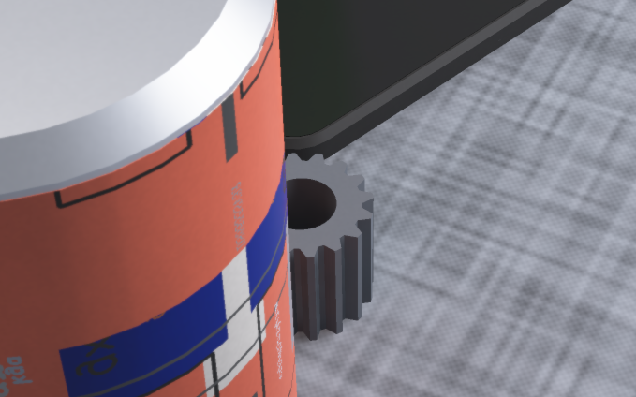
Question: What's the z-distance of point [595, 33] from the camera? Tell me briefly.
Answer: I'd say 36.2 centimetres.

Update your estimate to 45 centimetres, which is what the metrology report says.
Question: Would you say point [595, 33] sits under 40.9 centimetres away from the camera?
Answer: no

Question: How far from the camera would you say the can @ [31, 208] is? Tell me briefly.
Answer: It's 20.9 centimetres away.

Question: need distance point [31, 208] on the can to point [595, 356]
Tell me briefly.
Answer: It comes to 19.4 centimetres.

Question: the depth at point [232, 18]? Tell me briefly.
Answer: The depth is 22.3 centimetres.

